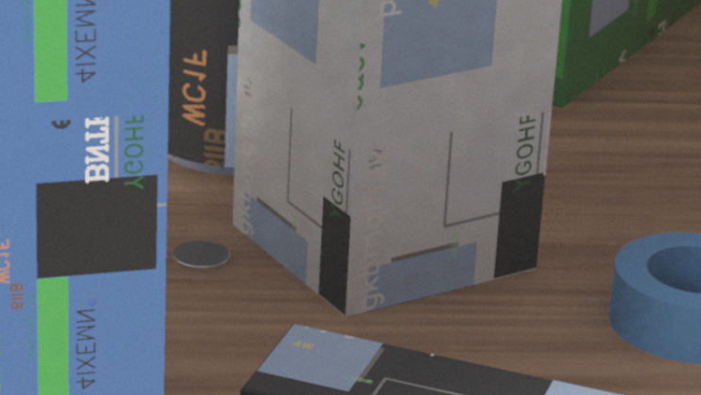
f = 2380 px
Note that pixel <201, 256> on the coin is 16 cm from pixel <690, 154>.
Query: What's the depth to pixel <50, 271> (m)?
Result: 0.415
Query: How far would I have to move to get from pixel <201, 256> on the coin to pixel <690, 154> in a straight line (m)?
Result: 0.16
